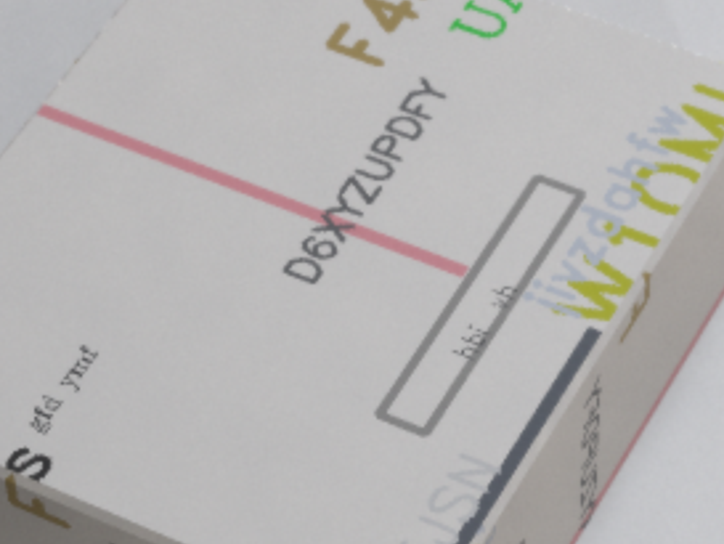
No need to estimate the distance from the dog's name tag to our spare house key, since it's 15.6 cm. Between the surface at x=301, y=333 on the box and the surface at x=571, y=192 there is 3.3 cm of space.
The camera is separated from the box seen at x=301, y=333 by 33.1 cm.
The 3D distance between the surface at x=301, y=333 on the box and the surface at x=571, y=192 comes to 3.3 cm.
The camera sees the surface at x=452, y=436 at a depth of 32.2 cm.
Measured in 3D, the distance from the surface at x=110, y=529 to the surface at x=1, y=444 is 1.4 cm.
